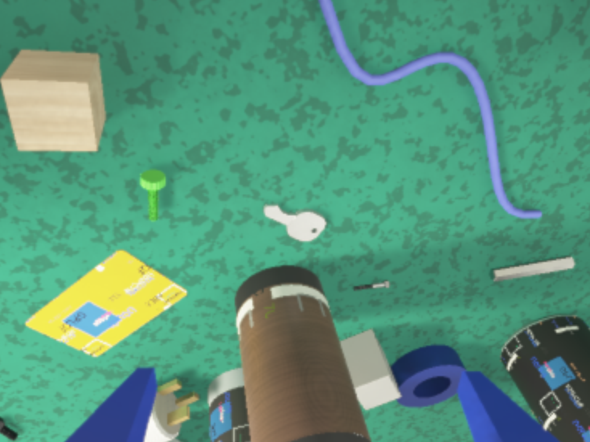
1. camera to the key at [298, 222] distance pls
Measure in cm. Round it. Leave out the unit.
27
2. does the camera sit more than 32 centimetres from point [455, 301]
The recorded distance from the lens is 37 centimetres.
Yep
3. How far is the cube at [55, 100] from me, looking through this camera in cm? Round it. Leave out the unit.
18
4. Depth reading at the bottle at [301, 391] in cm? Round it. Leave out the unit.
24
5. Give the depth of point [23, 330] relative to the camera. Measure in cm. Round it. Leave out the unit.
30
